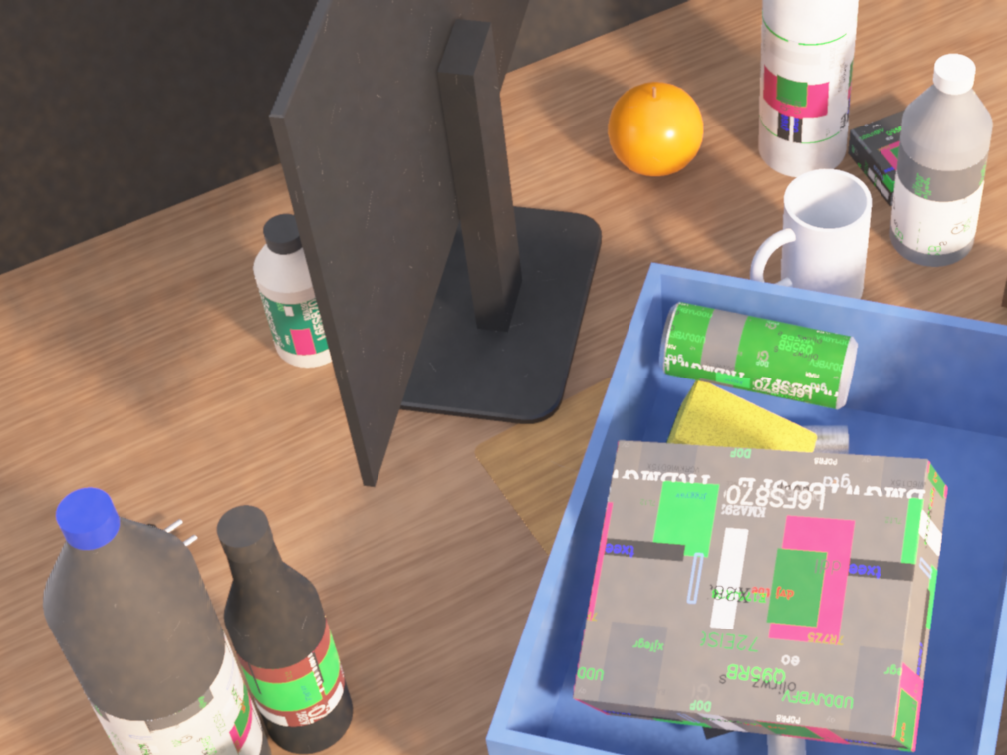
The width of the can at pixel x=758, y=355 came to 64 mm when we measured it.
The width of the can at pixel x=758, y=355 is 64 mm.
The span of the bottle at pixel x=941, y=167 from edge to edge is 84 mm.
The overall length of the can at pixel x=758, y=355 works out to 167 mm.
